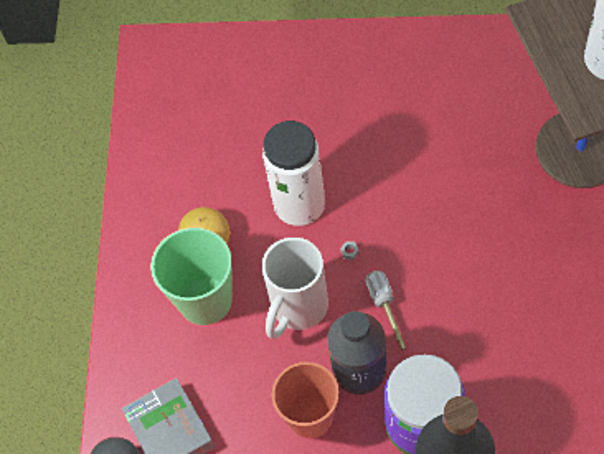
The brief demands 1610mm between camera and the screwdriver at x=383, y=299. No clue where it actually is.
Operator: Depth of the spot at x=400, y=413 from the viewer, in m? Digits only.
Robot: 1.195
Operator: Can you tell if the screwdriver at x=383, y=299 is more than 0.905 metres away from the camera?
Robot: yes
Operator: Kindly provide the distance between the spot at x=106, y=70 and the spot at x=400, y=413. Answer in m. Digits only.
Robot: 1.429
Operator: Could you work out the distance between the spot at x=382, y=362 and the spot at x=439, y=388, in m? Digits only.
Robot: 0.095
